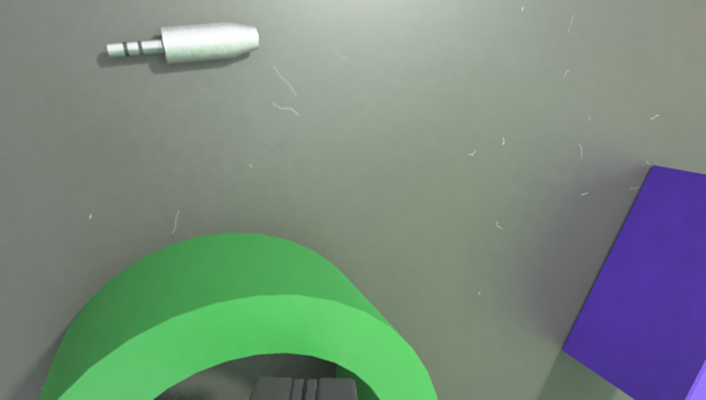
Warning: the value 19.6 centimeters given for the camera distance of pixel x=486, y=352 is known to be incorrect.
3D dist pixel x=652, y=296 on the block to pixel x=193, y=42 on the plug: 18.7 centimeters.
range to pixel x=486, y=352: 20.2 centimeters.
